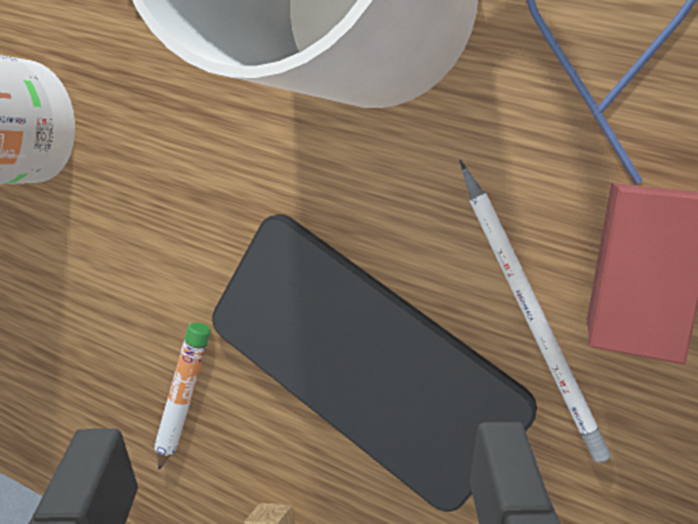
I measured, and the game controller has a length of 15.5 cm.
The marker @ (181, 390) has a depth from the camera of 31.7 cm.
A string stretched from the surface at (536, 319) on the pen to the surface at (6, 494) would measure 191.6 cm.
